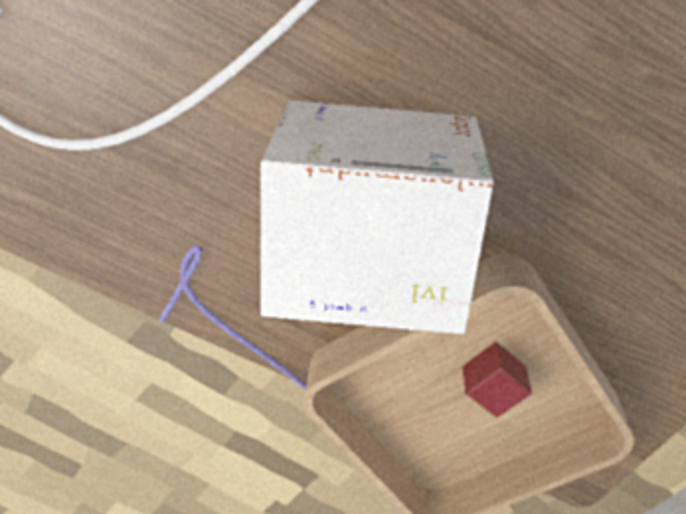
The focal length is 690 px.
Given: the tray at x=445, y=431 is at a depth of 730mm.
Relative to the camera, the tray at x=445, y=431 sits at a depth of 730mm.
